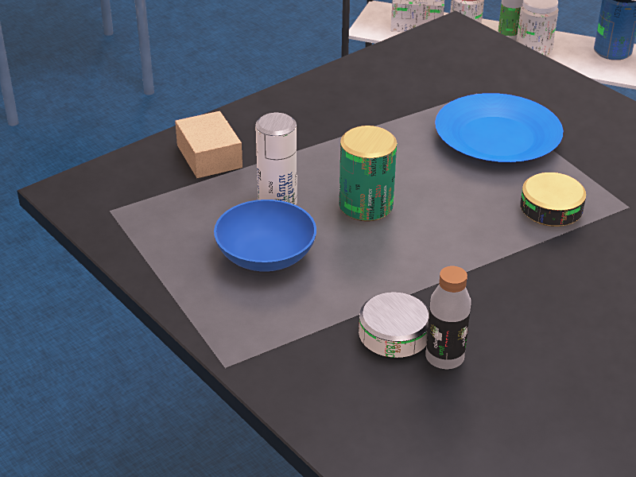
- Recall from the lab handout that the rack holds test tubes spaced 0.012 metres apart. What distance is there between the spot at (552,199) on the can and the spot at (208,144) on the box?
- Approximately 0.48 metres
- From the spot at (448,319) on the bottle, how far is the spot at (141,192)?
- Approximately 0.53 metres
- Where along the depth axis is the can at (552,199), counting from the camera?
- Approximately 1.51 metres
